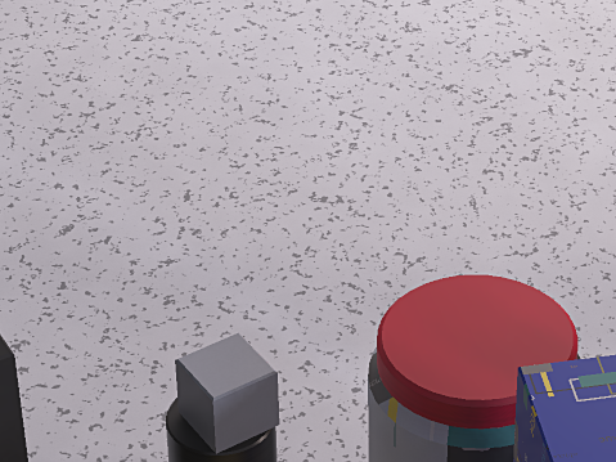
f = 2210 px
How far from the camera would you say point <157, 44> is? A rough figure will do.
127cm
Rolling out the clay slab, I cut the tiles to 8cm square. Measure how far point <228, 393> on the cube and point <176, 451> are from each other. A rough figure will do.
4cm
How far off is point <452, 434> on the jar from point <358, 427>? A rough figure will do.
17cm
